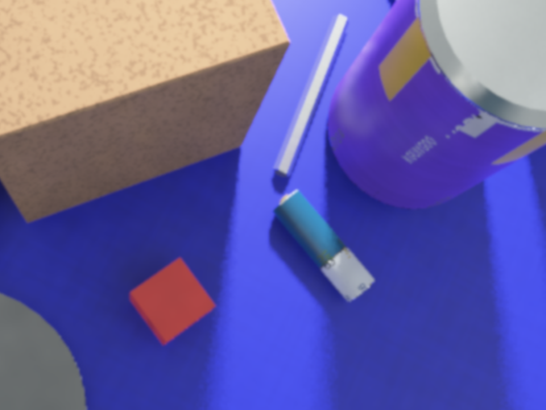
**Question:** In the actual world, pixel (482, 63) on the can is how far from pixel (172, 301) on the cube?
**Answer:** Roughly 13.7 centimetres.

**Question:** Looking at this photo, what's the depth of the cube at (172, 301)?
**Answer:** Roughly 26.6 centimetres.

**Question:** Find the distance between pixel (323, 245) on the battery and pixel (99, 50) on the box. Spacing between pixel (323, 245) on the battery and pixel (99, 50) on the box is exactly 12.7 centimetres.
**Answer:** 12.7 centimetres.

